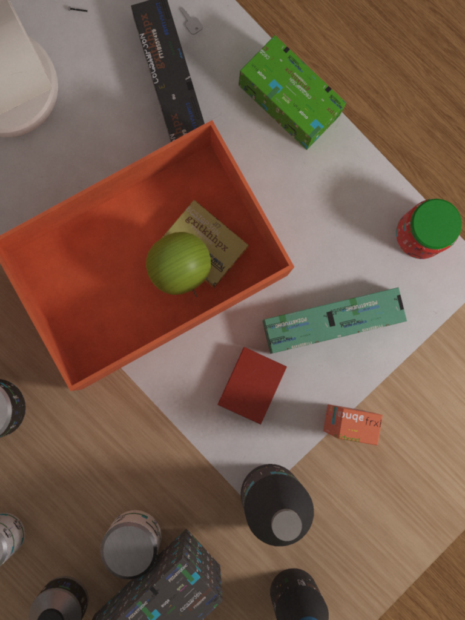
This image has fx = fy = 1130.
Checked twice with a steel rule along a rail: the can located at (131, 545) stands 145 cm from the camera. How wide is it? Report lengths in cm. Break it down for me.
Distance from the camera = 145.0 cm (your figure)
Endpoints: (106, 532), (156, 557)
Size in the image = √((156 - 106)² + (557 - 532)²) = 56 px
Actual size = distance from the camera · size in the image / focal length = 145.0 · 56 / 1130 = 7.2 cm
